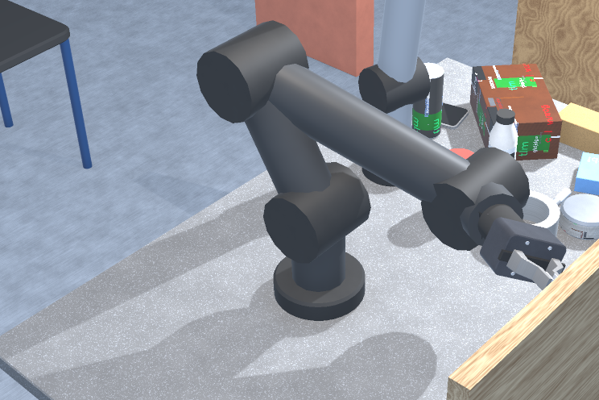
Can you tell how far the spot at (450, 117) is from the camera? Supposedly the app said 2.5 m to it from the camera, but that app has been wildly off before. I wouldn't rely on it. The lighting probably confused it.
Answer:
2 m.
